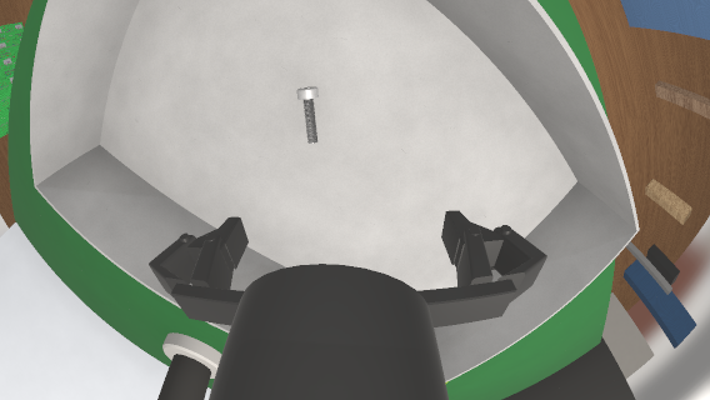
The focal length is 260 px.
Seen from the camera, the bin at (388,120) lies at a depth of 4.8 inches.
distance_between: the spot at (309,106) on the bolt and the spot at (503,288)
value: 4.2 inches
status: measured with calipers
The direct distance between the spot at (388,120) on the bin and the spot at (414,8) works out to 2.2 inches.
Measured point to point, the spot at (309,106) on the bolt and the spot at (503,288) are 4.2 inches apart.
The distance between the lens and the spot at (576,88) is 2.3 inches.
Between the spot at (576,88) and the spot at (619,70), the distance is 61.6 inches.
